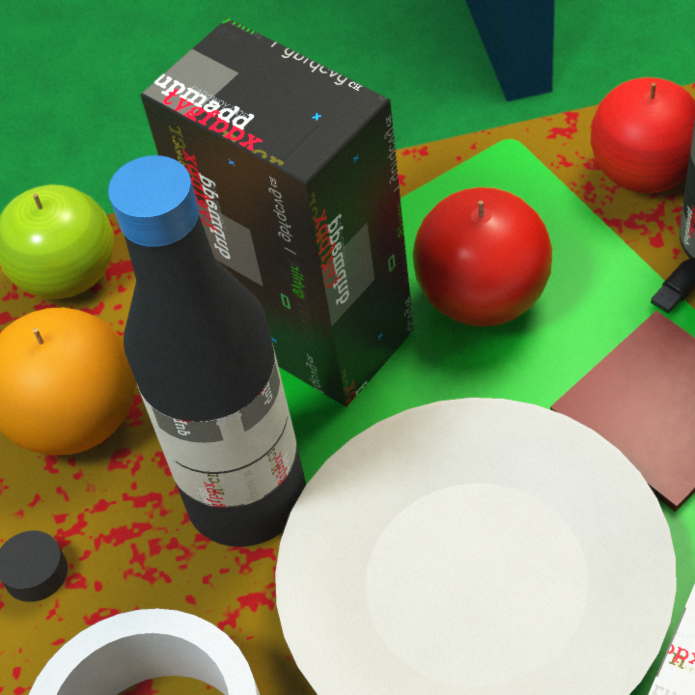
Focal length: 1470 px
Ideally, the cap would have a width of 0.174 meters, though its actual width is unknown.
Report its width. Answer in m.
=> 0.03 meters.
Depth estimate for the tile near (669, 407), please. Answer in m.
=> 0.751 meters.
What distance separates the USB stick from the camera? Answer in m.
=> 0.791 meters.
